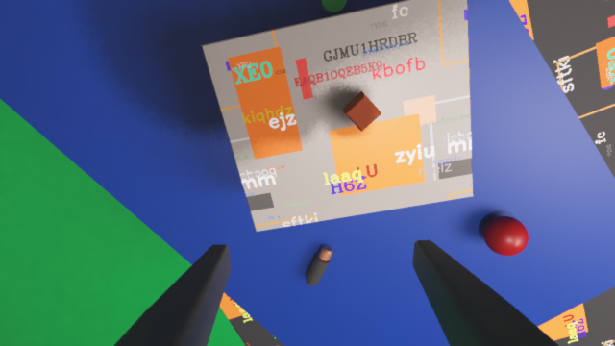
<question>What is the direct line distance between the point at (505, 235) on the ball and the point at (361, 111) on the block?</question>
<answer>8.6 inches</answer>
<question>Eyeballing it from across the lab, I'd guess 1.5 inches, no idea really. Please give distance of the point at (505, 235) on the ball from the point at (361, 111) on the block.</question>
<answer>8.6 inches</answer>
